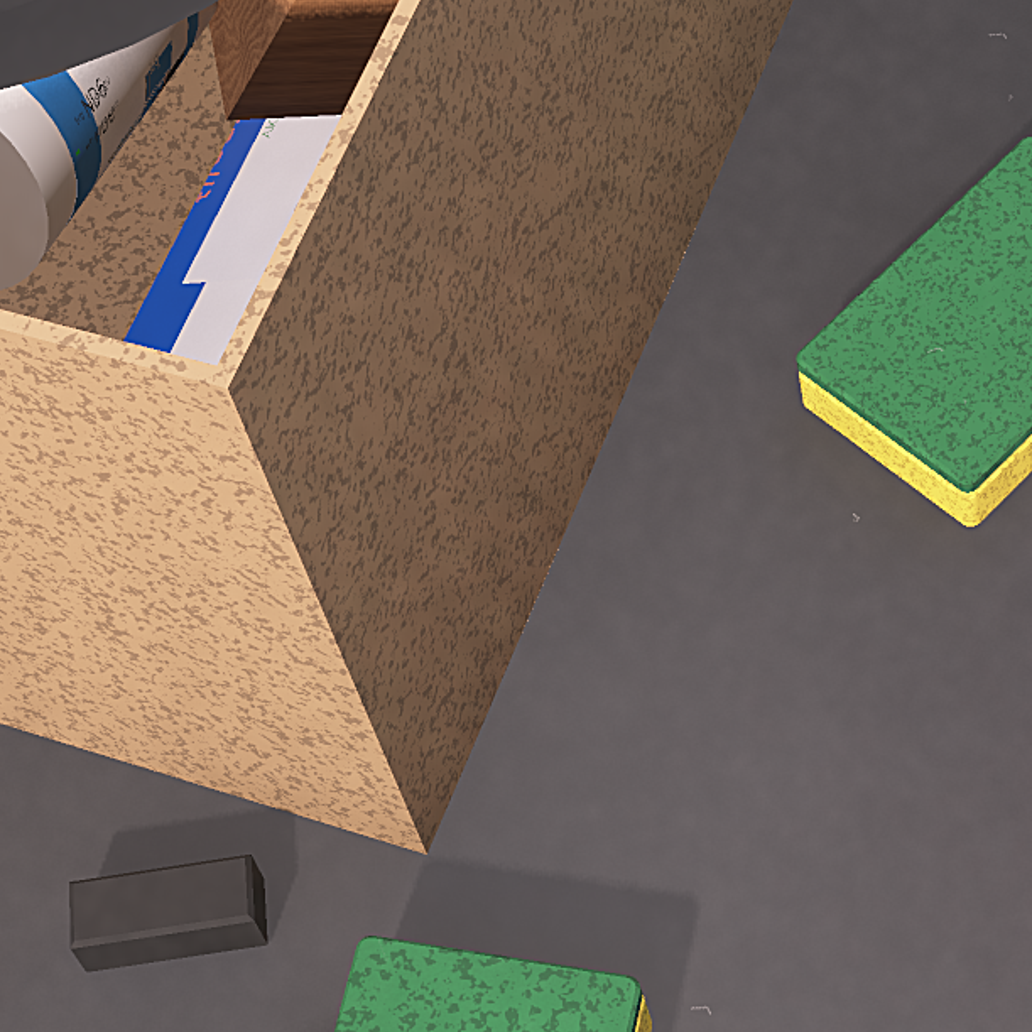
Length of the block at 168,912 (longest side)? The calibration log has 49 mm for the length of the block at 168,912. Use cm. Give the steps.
Physical size = 4.9 cm (from the question)
Answer: 4.9 cm
